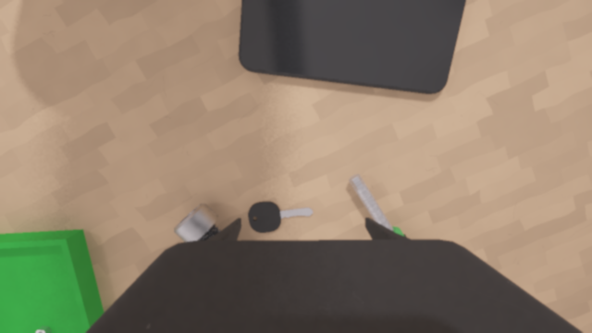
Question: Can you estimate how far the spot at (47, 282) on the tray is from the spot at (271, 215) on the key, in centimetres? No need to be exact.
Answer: 21 cm

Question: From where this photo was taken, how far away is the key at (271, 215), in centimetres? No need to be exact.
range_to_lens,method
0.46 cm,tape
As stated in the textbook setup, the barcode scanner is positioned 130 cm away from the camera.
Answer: About 22 cm, going by the photo. Is 0.46 cm a typo?

